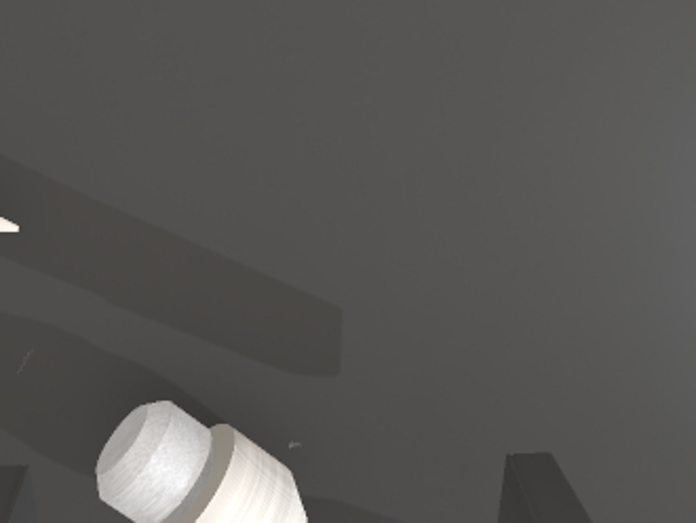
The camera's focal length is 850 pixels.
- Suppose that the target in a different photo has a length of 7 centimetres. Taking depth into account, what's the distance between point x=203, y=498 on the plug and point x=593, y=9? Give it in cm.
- Approximately 9 centimetres.
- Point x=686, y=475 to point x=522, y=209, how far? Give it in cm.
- Approximately 6 centimetres.
